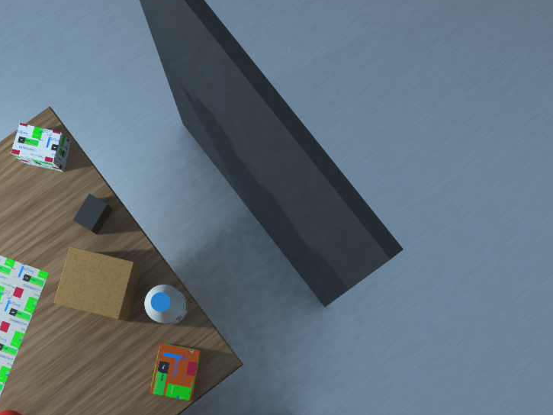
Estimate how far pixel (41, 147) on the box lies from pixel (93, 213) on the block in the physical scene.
0.14 metres

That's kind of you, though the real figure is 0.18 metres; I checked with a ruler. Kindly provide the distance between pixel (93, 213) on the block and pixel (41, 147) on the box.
0.18 metres

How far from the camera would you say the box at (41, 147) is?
1.82 metres

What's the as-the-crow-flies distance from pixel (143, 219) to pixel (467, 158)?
1.08 metres

